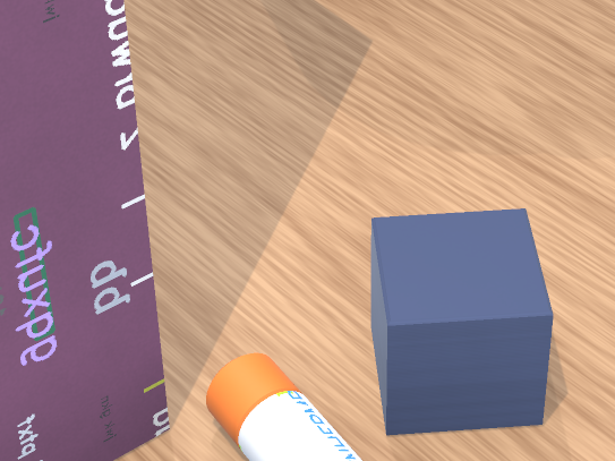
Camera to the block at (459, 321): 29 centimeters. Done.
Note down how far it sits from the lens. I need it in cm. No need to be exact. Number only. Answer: 29
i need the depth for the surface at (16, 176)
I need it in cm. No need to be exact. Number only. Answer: 26
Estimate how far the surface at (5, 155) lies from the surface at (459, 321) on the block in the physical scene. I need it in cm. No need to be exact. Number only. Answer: 8
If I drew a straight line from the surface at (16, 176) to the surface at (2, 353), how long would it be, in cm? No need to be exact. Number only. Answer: 3
